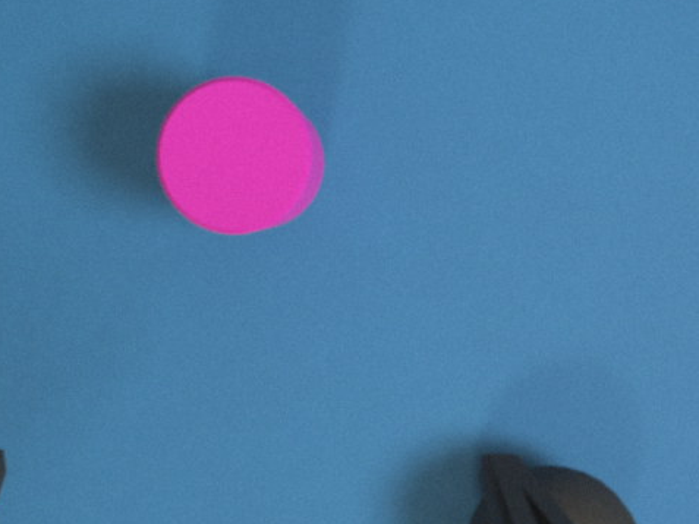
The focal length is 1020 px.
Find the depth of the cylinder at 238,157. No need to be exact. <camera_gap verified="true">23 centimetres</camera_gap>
23 centimetres
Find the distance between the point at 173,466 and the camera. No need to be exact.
28 centimetres
